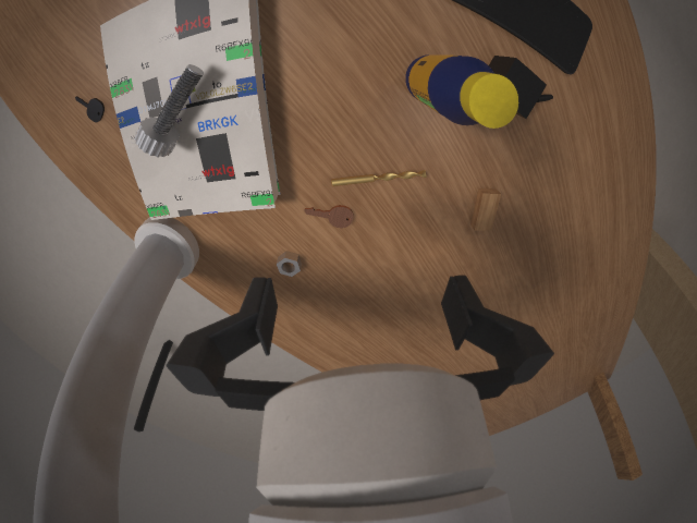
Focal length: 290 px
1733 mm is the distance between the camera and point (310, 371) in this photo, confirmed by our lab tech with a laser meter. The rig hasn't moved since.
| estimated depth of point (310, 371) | 1733 mm. |
